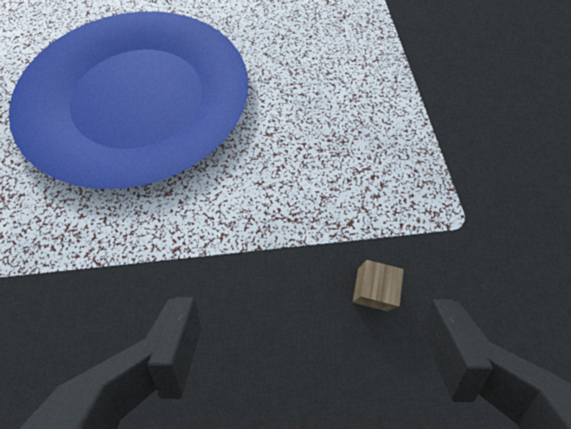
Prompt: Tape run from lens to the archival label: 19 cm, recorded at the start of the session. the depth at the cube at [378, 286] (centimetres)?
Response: 23.8

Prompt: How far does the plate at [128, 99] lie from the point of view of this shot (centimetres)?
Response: 33.7

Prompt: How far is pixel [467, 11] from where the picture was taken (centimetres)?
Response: 41.3

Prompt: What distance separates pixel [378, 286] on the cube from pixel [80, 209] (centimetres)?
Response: 26.7

